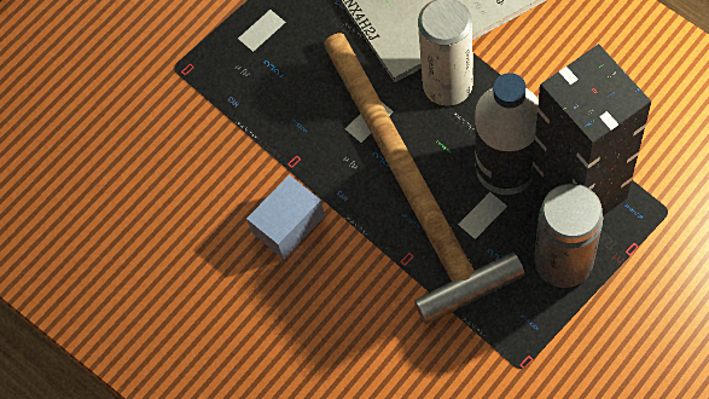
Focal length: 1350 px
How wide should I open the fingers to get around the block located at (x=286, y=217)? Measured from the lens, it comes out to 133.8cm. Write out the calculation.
Depth ≈ 133.8 cm, as given
Edges: (262, 241), (310, 191)
Size in pixels = √((310 − 262)² + (241 − 191)²) = 69 px
True size = depth × size in pixels / focal length = 133.8 × 69 / 1350 = 6.8 cm
